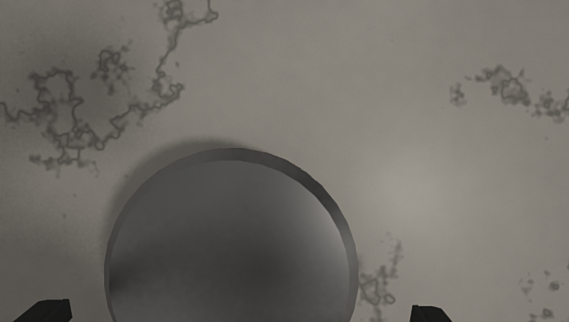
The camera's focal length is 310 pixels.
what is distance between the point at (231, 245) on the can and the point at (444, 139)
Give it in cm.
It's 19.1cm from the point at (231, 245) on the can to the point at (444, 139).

19.1cm.

